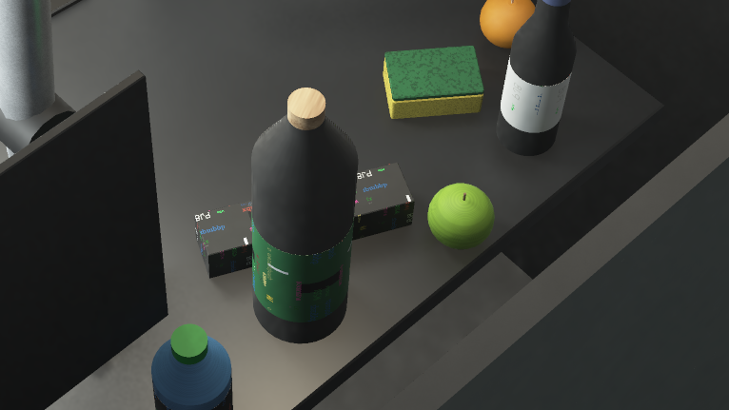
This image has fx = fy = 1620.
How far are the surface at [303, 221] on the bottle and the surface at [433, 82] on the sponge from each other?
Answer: Roughly 0.35 metres in a straight line.
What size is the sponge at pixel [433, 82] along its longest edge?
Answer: close to 0.1 metres
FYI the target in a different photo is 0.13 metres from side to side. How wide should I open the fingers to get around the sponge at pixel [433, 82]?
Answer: Around 0.07 metres across.
